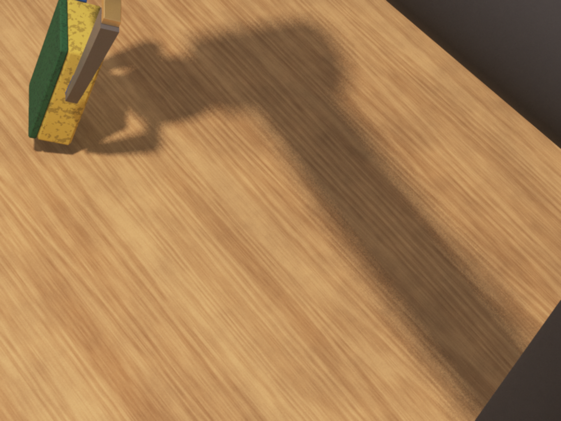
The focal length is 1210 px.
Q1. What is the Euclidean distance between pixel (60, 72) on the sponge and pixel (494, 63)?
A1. 51.3 centimetres.

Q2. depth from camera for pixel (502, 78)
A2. 41.6 centimetres.

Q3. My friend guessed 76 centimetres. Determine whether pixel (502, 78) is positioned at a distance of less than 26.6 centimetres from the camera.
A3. No.

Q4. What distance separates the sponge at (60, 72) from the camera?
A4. 87.2 centimetres.

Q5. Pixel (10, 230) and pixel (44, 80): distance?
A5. 11.3 centimetres.

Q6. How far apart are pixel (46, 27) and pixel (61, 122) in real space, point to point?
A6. 15.7 centimetres.

